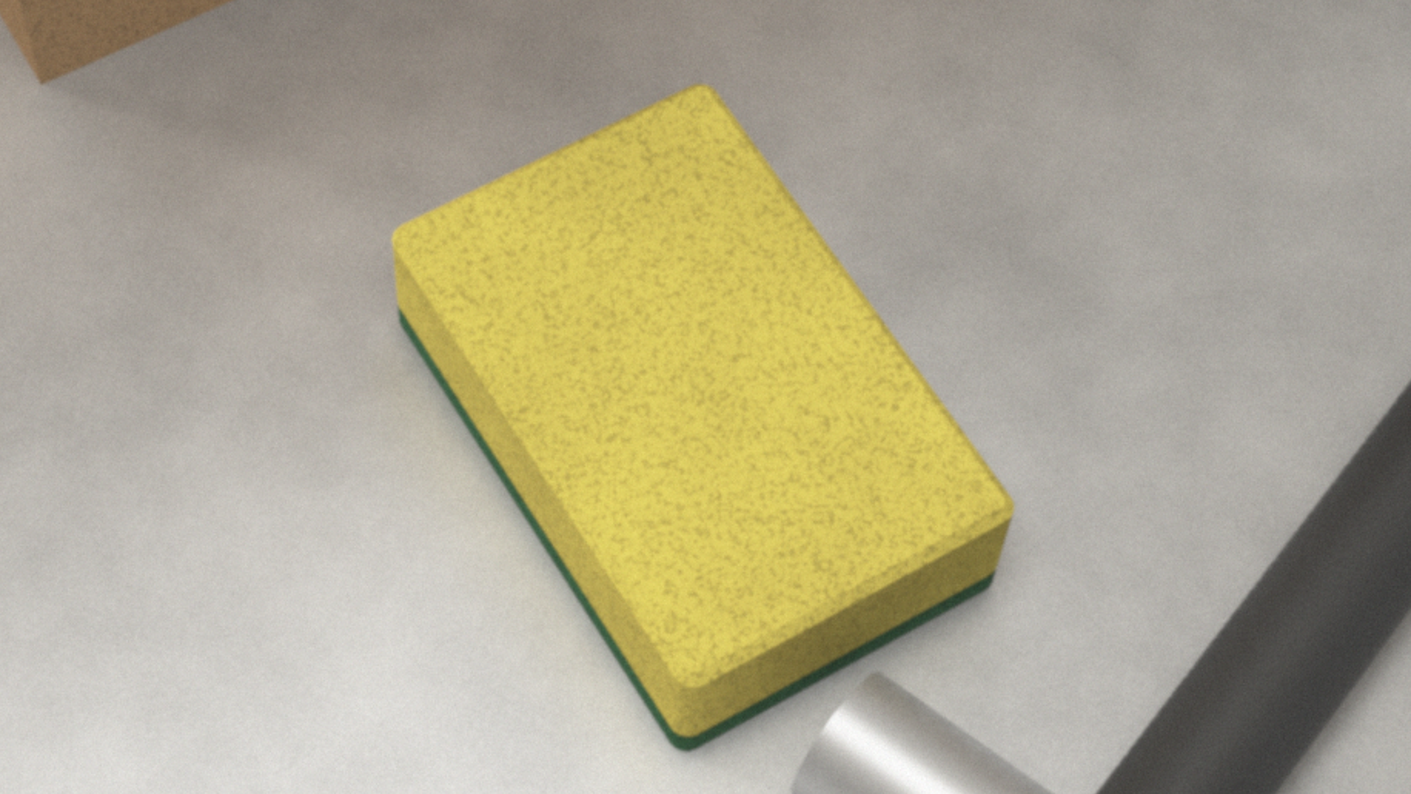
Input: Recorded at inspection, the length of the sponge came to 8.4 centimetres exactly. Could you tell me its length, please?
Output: 8.4 centimetres.
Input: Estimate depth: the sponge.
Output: 41.3 centimetres.
